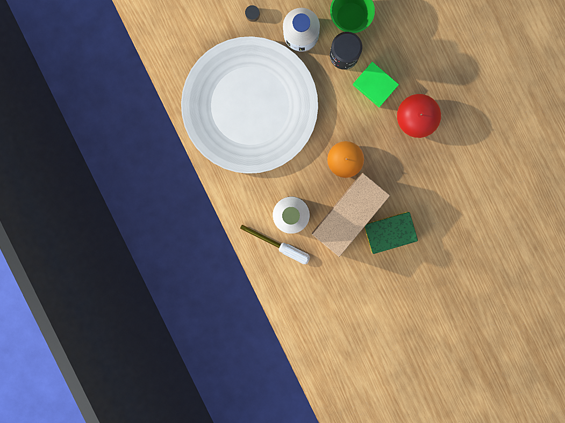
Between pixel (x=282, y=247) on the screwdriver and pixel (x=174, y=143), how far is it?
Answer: 99cm
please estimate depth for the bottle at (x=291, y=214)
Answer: 210cm
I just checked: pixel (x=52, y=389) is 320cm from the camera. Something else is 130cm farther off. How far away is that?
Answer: 450cm
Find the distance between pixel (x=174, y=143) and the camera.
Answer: 318cm
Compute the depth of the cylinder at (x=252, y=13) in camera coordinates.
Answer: 224cm
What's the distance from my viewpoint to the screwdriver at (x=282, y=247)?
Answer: 226cm
